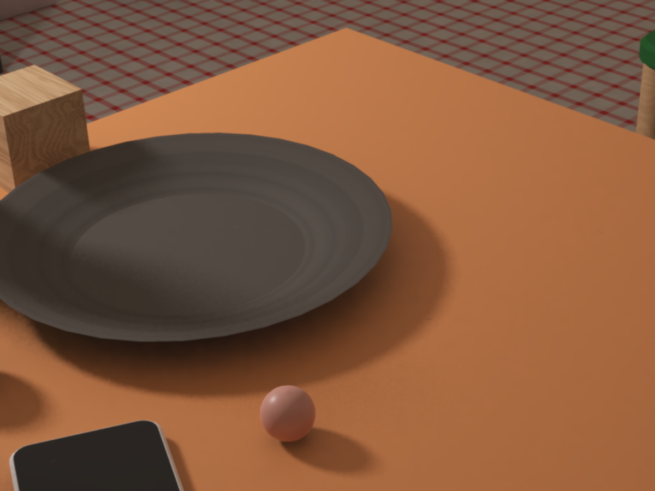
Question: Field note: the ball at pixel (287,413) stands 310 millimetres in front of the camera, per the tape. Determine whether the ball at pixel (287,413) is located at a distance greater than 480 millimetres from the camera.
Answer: no

